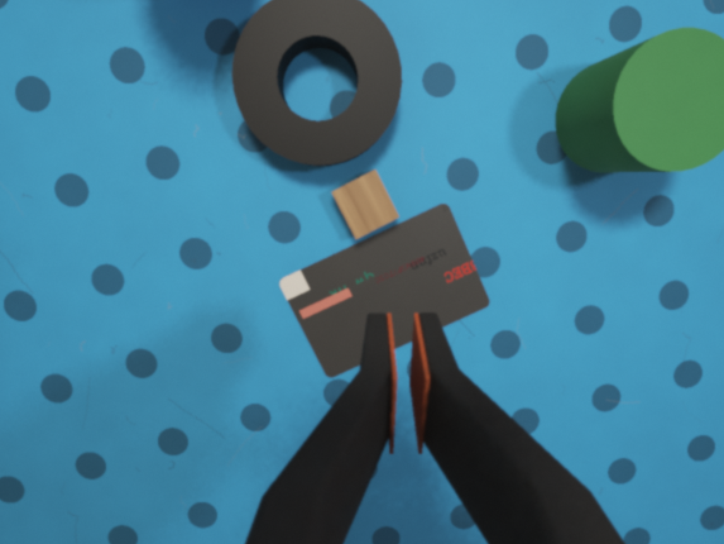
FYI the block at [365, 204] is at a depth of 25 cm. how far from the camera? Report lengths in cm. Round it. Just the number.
25
